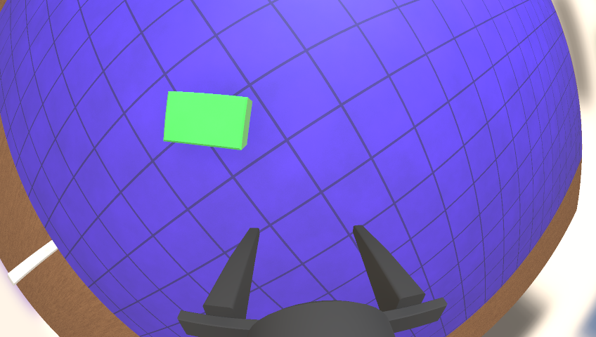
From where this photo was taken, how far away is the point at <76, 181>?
About 16.6 centimetres
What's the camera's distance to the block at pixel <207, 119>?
About 13.9 centimetres
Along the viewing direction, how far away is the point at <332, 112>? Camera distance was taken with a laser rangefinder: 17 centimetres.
17 centimetres
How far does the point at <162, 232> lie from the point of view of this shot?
About 17.5 centimetres
